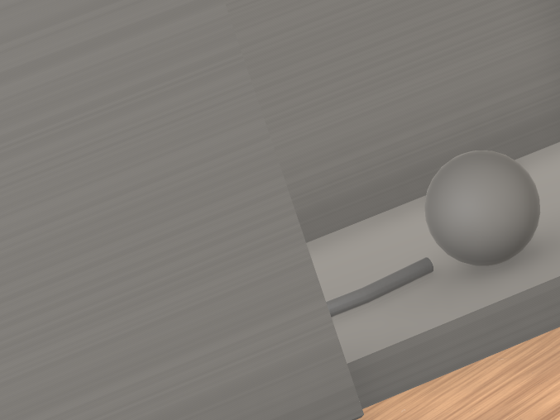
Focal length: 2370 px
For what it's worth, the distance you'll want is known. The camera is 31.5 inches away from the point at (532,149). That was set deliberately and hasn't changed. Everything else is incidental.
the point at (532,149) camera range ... 31.5 inches
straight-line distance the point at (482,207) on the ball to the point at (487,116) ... 5.2 inches
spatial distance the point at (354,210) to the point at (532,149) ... 2.6 inches
